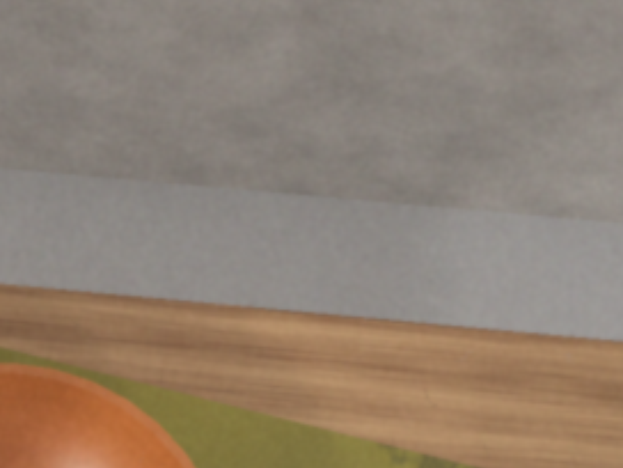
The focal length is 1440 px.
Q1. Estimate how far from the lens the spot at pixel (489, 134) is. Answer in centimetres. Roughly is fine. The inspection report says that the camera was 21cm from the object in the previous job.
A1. 107cm

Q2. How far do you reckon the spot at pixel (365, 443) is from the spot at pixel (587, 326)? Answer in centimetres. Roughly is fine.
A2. 71cm

